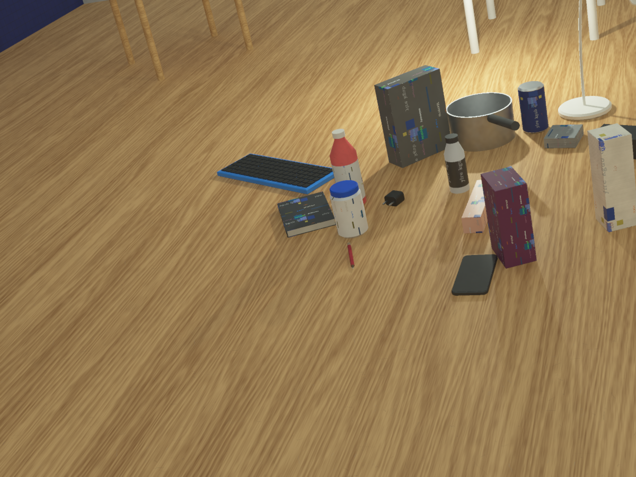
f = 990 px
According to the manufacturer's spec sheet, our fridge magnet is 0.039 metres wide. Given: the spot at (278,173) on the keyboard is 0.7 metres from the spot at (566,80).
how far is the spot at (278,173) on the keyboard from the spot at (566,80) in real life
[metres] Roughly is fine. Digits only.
0.7
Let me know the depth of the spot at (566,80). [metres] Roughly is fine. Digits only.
2.2
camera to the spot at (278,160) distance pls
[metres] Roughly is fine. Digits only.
2.1
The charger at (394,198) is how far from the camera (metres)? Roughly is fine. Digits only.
1.8
